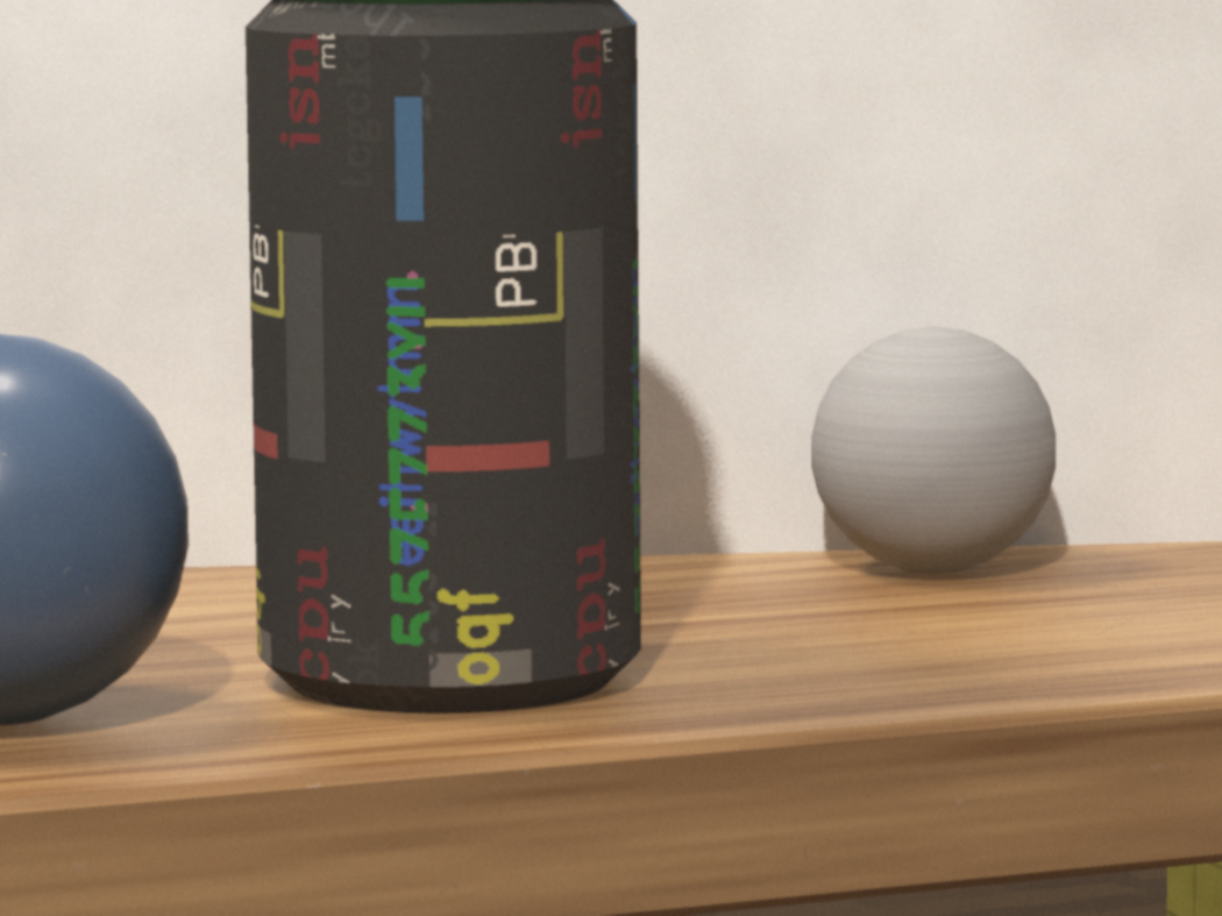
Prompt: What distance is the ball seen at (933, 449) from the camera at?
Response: 34.7 inches, roughly.

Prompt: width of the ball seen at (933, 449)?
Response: Around 1.9 inches, I'd say.

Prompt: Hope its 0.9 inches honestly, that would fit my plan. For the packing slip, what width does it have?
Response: Roughly 1.9 inches.

